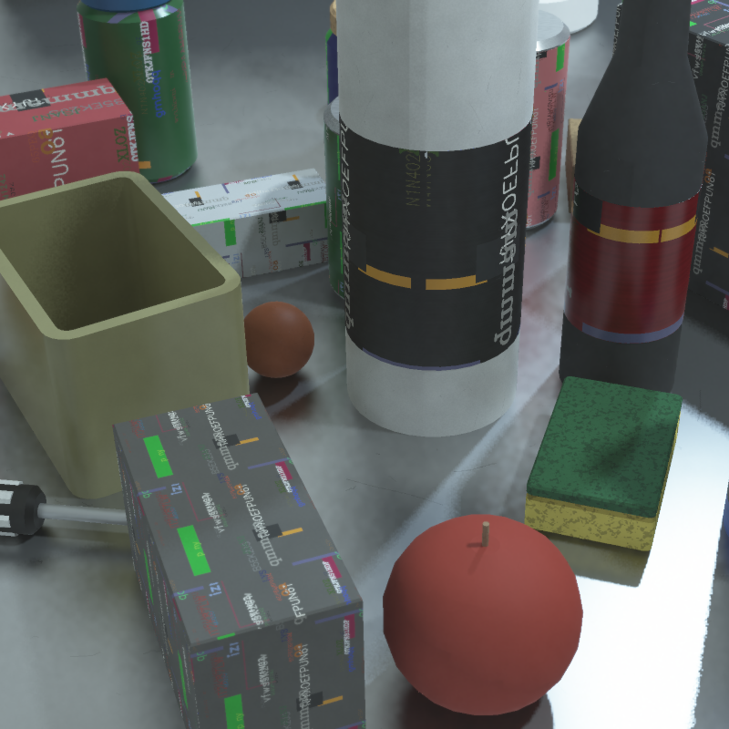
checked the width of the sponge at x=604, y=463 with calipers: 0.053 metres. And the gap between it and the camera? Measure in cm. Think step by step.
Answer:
Physical size = 5.3 cm (given)
Edges: (539, 448), (668, 474)
Size in pixels = √((668 - 539)² + (474 - 448)²) = 132 px
Focal length ≈ 1370 px
Depth = focal length · physical size / size in pixels = 1370 · 5.3 / 132 = 55.0 cm
